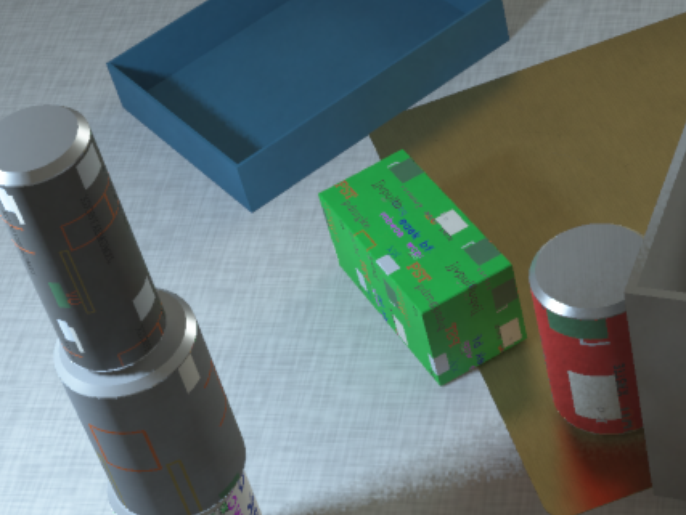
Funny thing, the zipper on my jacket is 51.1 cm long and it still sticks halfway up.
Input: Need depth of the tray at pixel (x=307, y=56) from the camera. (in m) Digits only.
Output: 1.413
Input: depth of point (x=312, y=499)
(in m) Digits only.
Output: 1.118
